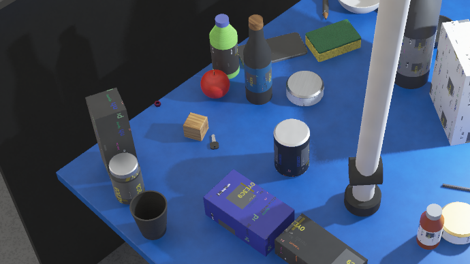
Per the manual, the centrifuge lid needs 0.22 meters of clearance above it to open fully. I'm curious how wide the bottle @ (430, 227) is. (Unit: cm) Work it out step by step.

Depth ≈ 171.0 cm
Opposite edges: (419, 224), (442, 229)
Span in the image = √((442 - 419)² + (229 - 224)²) = 24 px
Focal length ≈ 890 px
Physical span = depth × span in the image / focal length = 171.0 × 24 / 890 = 4.6 cm
